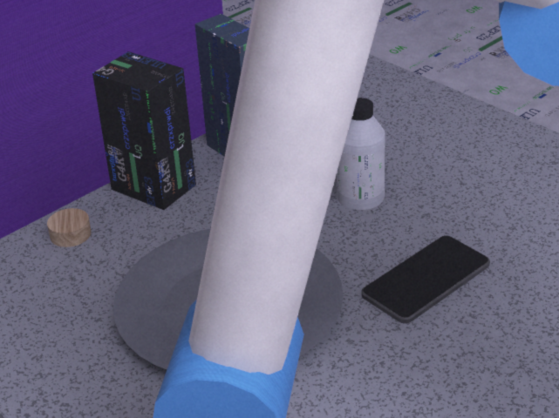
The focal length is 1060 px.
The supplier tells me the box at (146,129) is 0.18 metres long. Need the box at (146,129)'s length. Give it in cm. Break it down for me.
Actual span = 18.0 cm, as given
No estimate is needed, so the answer is 18.0 cm.
